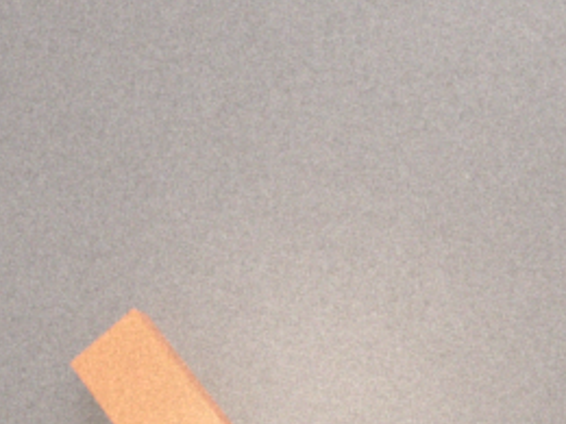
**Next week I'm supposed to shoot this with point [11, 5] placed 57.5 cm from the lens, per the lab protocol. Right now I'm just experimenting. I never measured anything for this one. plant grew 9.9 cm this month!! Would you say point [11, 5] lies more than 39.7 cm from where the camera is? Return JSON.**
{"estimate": false}

